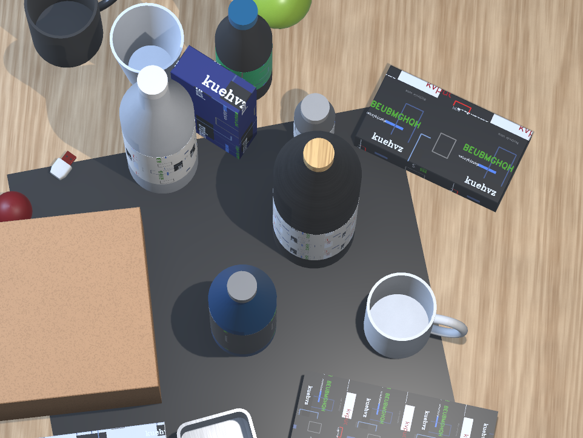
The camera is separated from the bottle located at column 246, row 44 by 3 meters.
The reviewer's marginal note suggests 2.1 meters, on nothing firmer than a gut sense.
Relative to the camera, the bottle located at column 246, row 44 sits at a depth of 3 meters.
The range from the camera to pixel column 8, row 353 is 3 meters.
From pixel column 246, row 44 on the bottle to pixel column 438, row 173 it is 0.3 meters.
